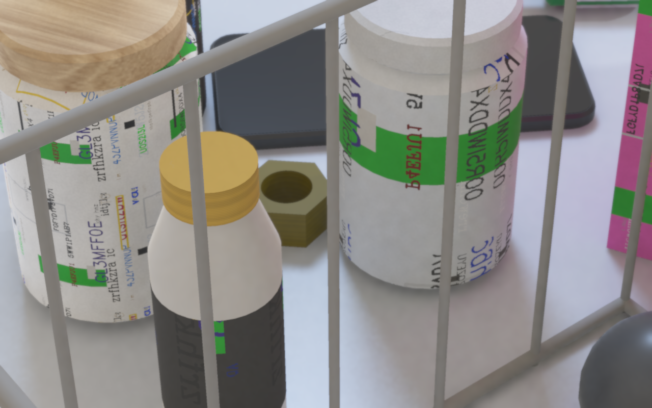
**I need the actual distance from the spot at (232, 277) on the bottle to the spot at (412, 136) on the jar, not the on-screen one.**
About 9.9cm.

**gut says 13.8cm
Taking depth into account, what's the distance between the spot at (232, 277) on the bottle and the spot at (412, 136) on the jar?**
It's about 9.9cm.

